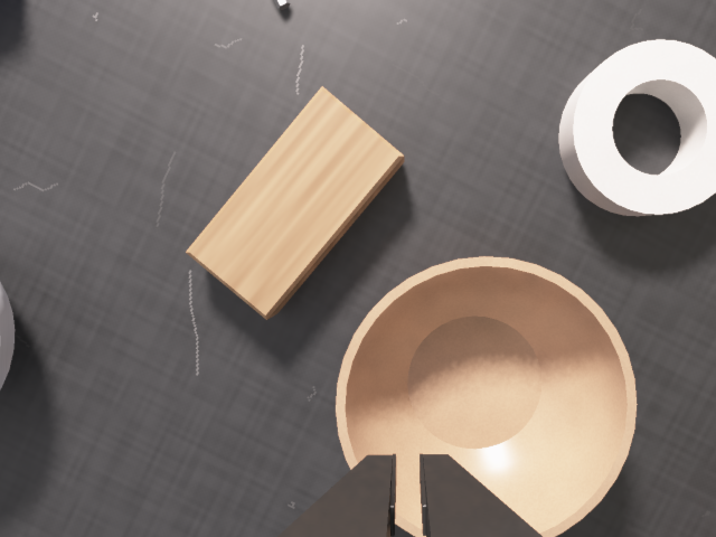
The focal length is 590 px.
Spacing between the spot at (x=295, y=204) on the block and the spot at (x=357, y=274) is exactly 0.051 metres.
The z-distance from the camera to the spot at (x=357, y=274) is 0.306 metres.
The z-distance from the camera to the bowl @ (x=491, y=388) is 0.297 metres.
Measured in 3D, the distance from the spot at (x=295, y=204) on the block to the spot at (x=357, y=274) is 0.051 metres.
